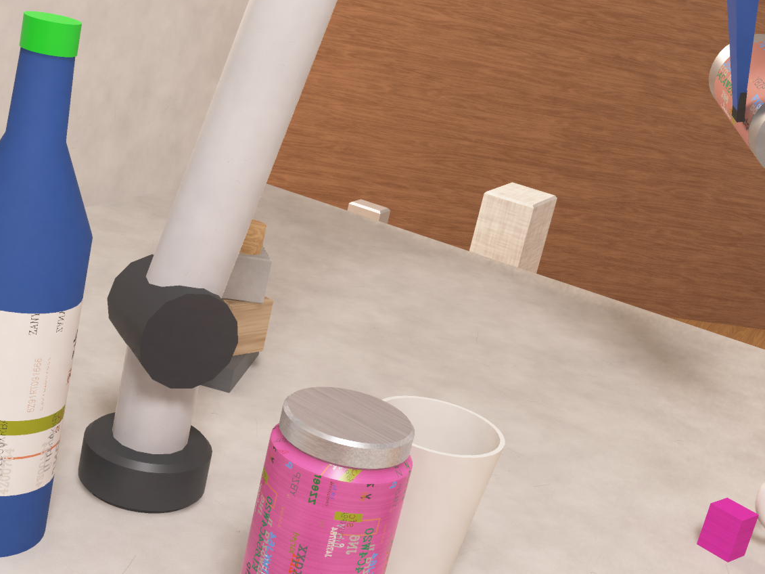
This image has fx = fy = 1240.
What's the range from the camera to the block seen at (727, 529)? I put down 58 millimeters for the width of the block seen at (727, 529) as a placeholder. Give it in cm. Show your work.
Actual size ~ 3.4 cm
Endpoints: (704, 521), (750, 538)
Size in pixels = sqrt((750 - 704)**2 + (538 - 521)**2) = 49 px
Depth = focal length * actual size / size in pixels = 1240 * 3.4 / 49 = 86.0 cm
